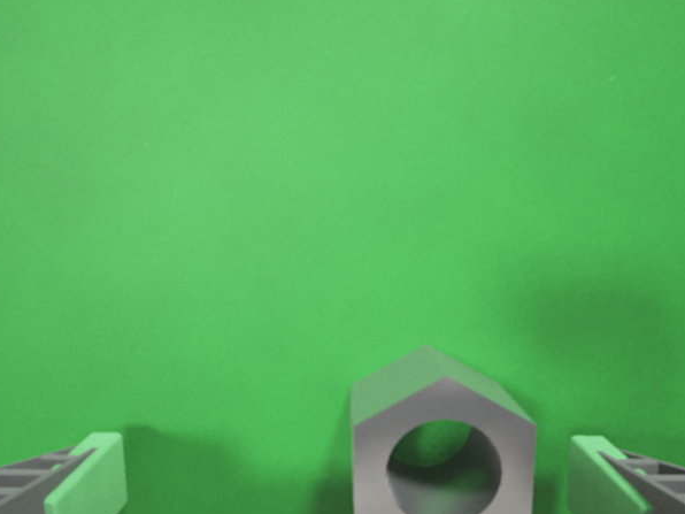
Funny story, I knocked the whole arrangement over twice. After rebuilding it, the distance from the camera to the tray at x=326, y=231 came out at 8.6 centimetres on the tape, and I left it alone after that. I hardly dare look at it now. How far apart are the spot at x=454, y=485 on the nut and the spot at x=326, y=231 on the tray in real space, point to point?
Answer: 6.1 centimetres.
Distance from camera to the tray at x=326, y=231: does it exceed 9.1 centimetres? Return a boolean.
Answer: False
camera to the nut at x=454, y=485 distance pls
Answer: 8.4 centimetres.
